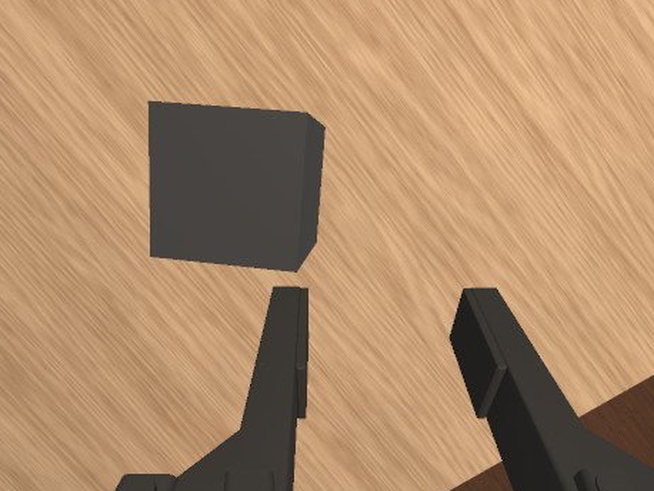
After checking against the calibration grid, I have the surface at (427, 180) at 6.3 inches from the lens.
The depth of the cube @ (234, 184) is 4.7 inches.
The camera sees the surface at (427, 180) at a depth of 6.3 inches.
